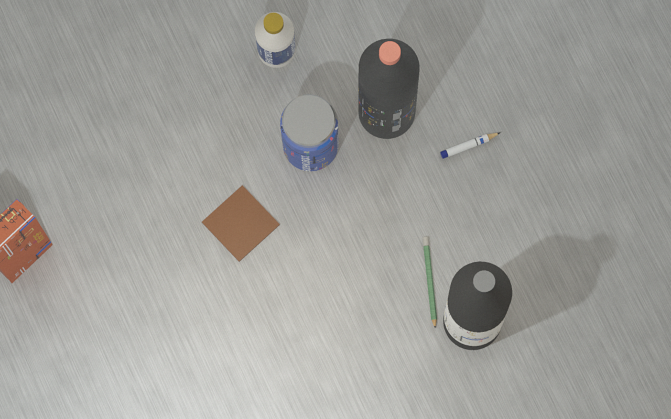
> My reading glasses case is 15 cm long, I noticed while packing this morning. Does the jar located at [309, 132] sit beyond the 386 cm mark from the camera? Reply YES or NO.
NO
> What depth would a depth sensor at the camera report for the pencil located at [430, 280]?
331 cm
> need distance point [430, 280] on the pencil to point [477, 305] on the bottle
28 cm
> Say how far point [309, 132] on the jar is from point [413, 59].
20 cm
